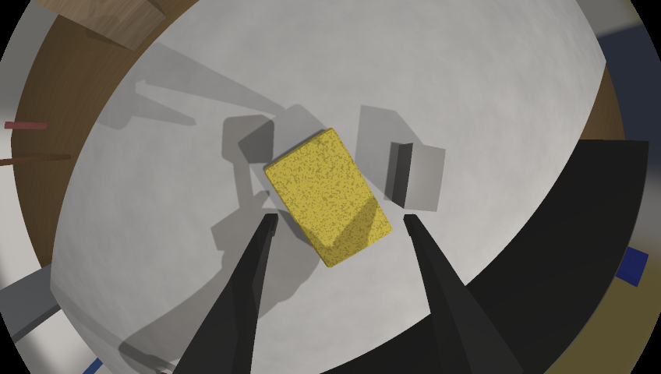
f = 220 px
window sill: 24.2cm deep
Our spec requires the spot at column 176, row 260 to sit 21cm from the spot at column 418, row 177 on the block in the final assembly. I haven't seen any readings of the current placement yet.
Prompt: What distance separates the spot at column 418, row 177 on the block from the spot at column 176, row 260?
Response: 28.1cm

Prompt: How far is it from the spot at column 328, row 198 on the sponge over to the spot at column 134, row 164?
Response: 24.3cm

